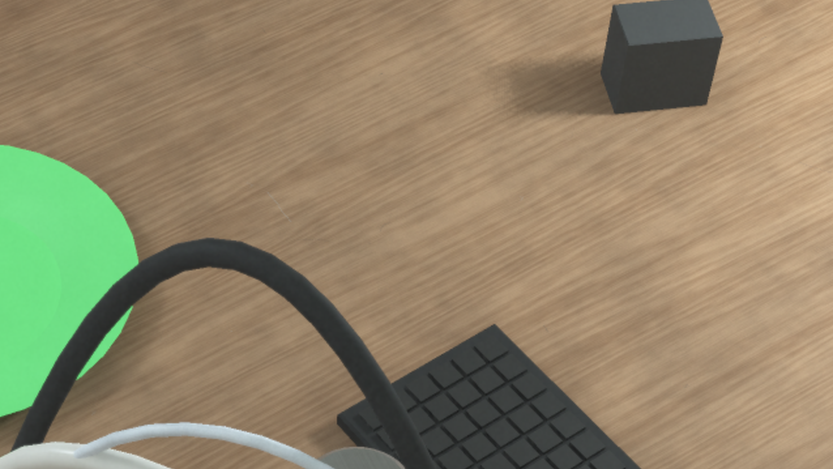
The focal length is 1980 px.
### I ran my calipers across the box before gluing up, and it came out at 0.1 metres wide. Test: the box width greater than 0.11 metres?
no

